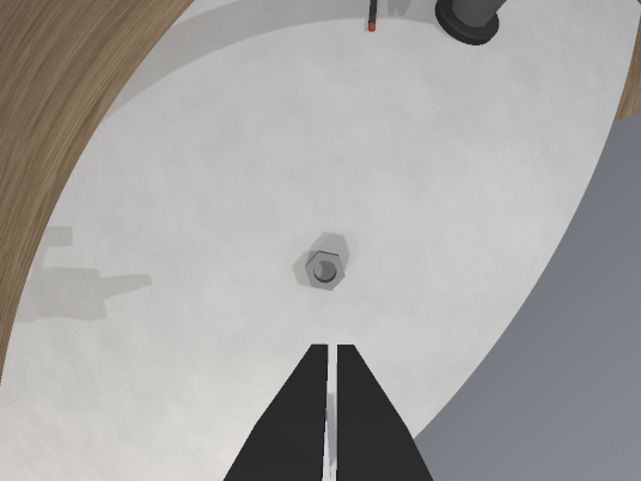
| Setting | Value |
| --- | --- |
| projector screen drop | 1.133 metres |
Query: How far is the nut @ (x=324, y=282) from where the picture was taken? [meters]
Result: ~0.354 metres
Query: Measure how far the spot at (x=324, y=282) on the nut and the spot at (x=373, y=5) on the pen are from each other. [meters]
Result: ~0.352 metres
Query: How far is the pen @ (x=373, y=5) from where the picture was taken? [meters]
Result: ~0.349 metres
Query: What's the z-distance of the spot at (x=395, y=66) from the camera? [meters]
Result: ~0.362 metres
